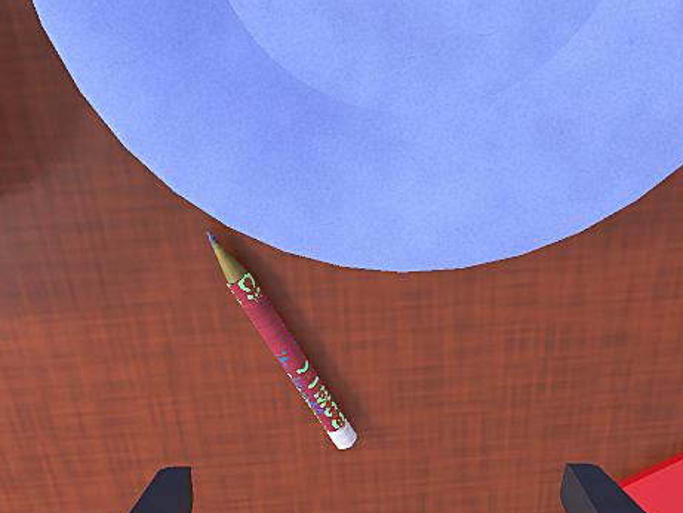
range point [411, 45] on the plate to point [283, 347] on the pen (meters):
0.107
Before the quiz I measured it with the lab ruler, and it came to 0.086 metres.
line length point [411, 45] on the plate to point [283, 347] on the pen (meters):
0.086
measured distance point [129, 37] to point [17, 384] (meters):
0.11
